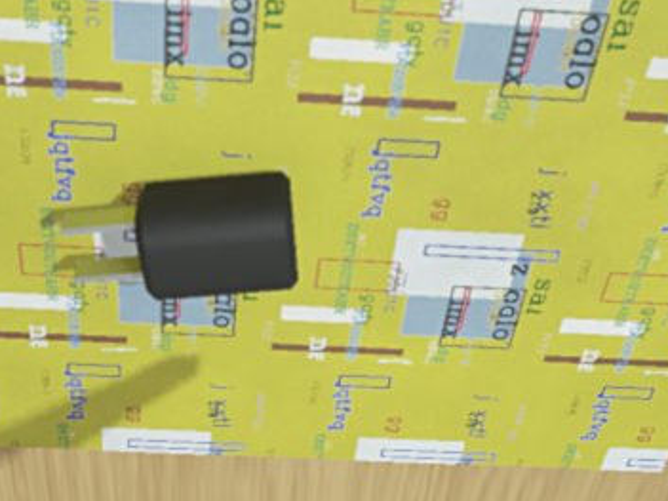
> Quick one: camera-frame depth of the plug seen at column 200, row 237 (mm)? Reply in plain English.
Roughly 186mm.
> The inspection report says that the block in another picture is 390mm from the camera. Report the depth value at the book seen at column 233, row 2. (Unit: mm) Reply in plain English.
That's 179mm.
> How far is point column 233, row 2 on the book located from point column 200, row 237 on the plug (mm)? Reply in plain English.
My estimate is 46mm.
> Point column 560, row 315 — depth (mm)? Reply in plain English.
Point column 560, row 315 sits about 232mm away.
